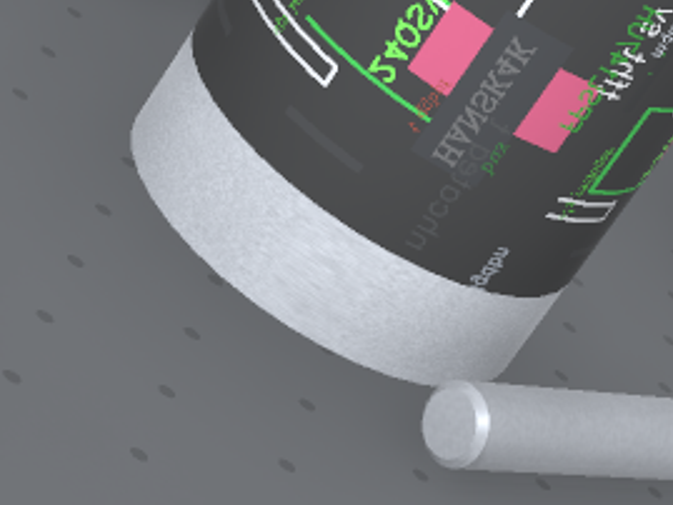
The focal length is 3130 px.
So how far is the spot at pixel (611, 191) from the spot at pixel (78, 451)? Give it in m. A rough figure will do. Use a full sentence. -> The Euclidean distance from the spot at pixel (611, 191) to the spot at pixel (78, 451) measures 0.08 m.
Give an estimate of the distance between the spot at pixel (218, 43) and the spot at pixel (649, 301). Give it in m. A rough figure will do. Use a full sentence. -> Measured in 3D, the distance from the spot at pixel (218, 43) to the spot at pixel (649, 301) is 0.09 m.
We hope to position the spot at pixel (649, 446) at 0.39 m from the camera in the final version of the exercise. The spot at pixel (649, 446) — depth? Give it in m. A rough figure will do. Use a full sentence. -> Along the camera's viewing axis, the spot at pixel (649, 446) is 0.38 m out.
